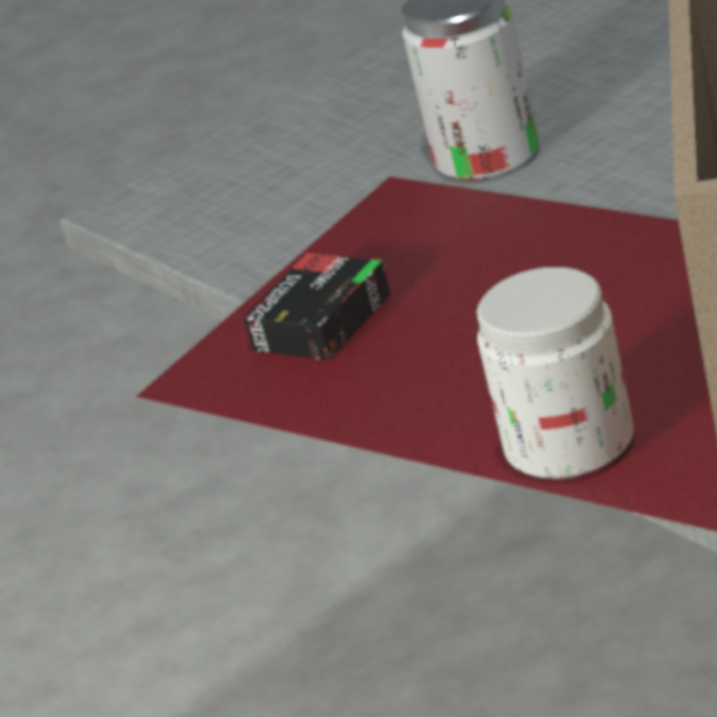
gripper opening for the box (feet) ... 0.3
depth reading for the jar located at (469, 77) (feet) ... 5.7
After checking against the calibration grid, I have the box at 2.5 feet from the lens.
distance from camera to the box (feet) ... 2.5
